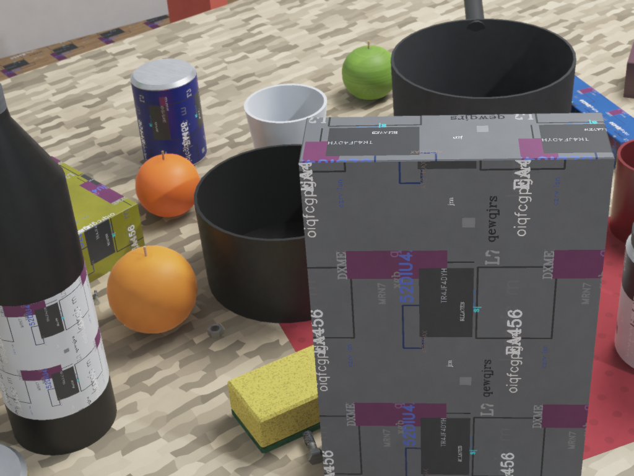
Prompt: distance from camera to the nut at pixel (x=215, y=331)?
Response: 40.4 inches

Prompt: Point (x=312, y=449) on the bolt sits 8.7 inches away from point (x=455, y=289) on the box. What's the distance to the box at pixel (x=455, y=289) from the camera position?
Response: 29 inches

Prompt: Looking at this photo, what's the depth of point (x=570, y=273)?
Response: 28.4 inches

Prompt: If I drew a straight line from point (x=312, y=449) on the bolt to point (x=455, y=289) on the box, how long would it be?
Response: 8.7 inches

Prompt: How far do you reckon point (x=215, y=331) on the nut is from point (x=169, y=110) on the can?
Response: 12.2 inches

